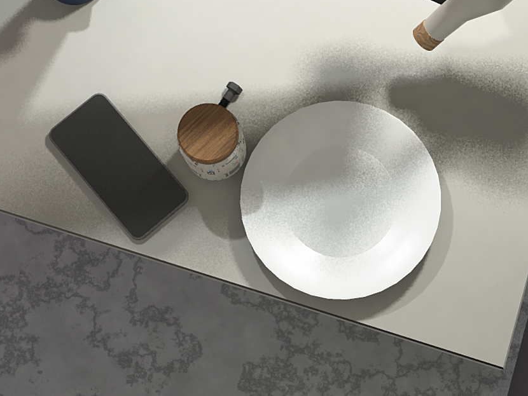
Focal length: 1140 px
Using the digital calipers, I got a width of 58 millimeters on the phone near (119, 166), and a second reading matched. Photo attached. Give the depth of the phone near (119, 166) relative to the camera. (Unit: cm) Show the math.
Actual span ≈ 5.8 cm, as given
Edge pixels: (91, 189), (145, 143)
Apparent span = √((145 - 91)² + (189 - 143)²) = 71 px
Depth = focal length · actual span / apparent span = 1140 · 5.8 / 71 = 93.1 cm
